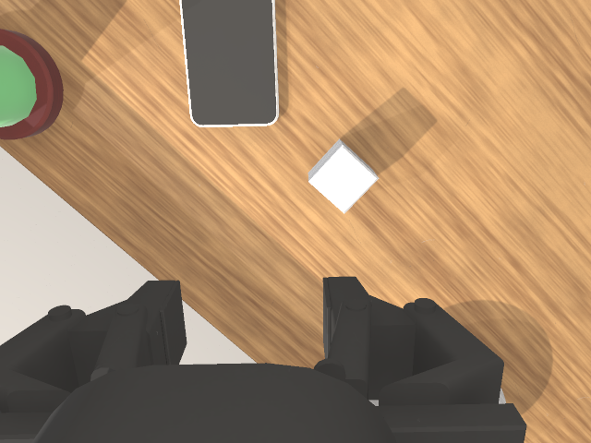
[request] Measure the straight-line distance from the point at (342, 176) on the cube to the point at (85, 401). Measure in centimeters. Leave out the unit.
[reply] 33
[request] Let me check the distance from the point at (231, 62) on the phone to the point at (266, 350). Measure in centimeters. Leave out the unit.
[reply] 28
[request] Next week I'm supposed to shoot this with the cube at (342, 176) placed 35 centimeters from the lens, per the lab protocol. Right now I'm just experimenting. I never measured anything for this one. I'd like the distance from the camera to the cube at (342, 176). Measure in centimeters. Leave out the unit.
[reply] 37.8
